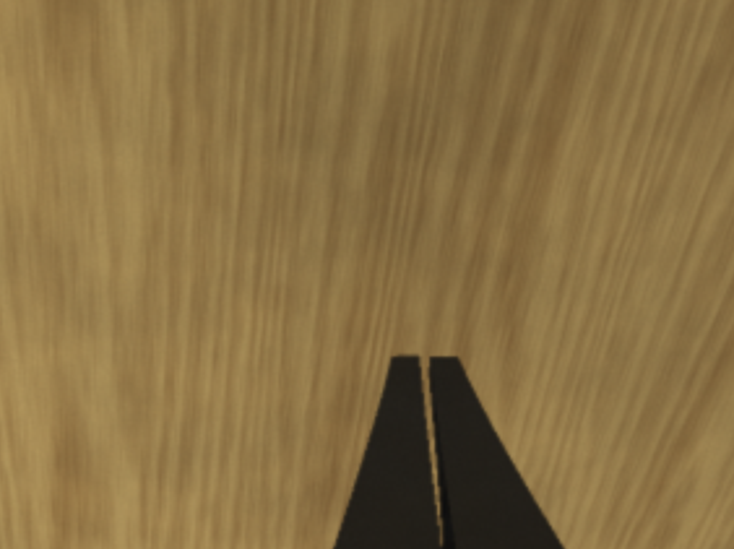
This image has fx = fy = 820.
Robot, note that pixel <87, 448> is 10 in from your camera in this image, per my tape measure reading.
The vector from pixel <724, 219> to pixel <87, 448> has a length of 8 in.
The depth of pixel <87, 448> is 10 in.
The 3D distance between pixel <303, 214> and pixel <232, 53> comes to 2 in.
